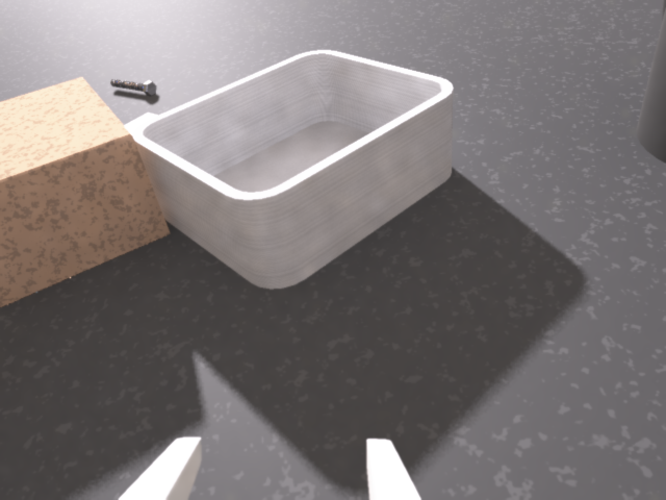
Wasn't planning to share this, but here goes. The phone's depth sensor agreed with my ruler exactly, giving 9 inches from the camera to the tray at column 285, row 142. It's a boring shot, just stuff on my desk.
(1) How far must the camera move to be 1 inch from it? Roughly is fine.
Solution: 8 inches
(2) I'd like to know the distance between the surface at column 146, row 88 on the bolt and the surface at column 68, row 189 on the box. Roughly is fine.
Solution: approximately 6 inches
